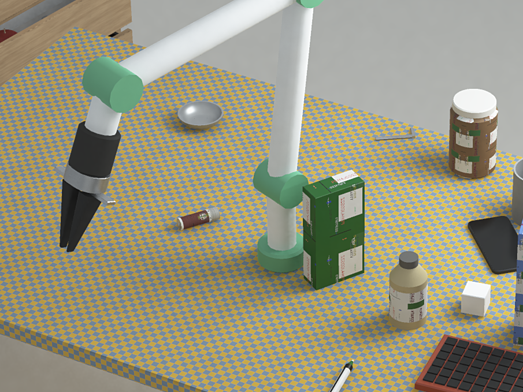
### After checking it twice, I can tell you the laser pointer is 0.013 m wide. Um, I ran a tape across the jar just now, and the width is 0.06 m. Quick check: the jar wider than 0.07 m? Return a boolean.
False

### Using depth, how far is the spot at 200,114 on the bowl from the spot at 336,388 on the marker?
Around 0.62 m.

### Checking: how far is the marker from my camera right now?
Around 2.84 m.

